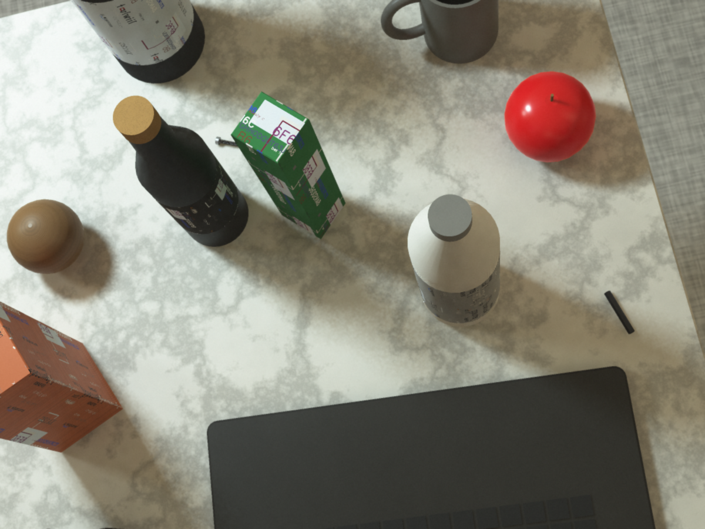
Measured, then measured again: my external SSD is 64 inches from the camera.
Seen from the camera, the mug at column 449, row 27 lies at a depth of 35.9 inches.
